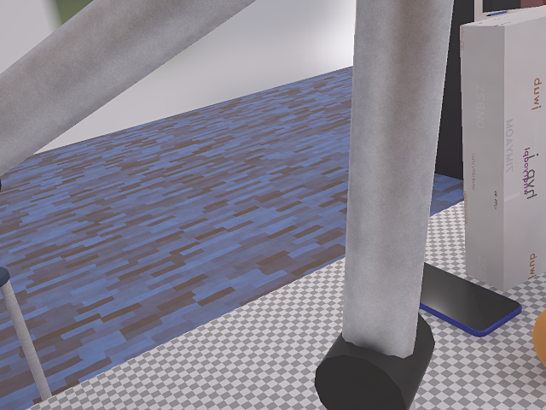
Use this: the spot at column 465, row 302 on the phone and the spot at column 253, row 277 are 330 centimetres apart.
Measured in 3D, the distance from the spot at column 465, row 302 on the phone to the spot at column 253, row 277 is 330 centimetres.
